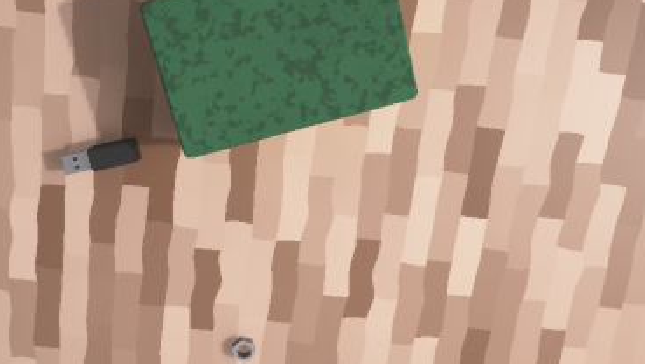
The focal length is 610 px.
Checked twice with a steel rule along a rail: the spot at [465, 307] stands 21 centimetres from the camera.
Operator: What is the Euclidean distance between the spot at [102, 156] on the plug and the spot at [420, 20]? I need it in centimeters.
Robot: Straight line: 10.5 cm.
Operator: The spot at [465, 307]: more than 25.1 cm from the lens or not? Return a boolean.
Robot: False
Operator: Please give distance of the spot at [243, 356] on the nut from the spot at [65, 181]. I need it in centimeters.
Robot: 8.2 cm
